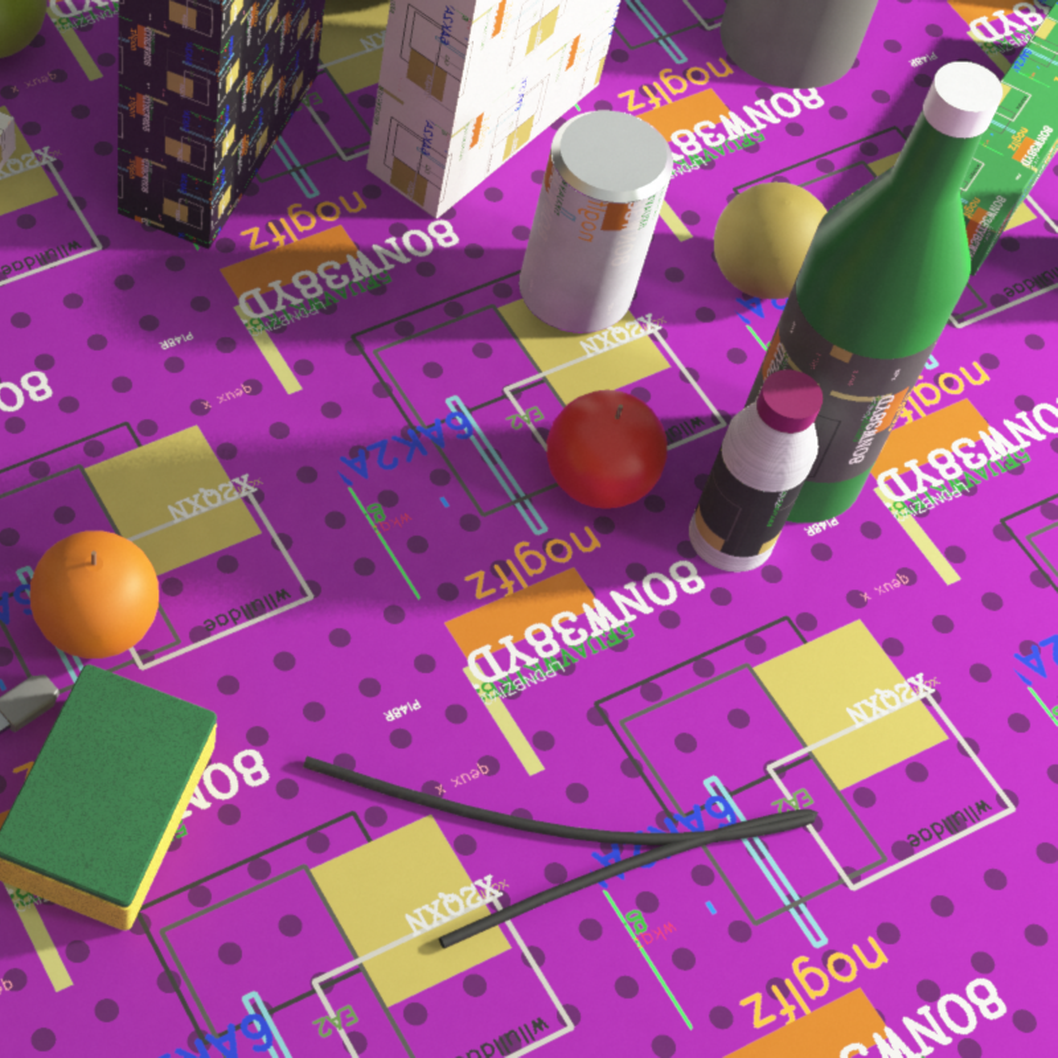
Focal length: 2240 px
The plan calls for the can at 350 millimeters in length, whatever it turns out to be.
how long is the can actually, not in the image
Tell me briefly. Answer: I'd say 131 millimeters.
